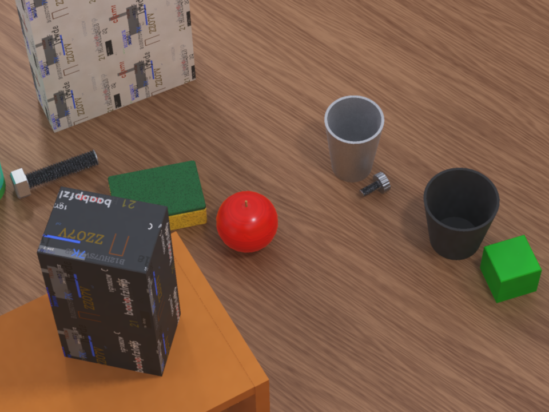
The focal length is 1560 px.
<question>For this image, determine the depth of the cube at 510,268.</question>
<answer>~1.69 m.</answer>
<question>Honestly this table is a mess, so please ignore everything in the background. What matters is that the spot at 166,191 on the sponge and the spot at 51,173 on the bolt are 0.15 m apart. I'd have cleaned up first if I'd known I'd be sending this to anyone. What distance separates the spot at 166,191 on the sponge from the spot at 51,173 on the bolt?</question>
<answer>0.15 m.</answer>
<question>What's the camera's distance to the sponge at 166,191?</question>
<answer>~1.89 m.</answer>
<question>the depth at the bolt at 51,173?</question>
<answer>~1.92 m.</answer>
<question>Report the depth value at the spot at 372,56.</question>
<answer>~2.05 m.</answer>
